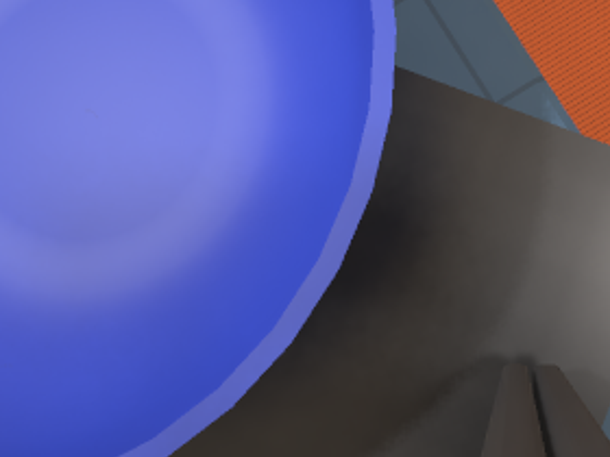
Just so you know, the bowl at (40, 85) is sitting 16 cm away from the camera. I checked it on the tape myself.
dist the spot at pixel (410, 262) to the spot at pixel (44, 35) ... 9.5 cm
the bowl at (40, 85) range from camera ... 16 cm
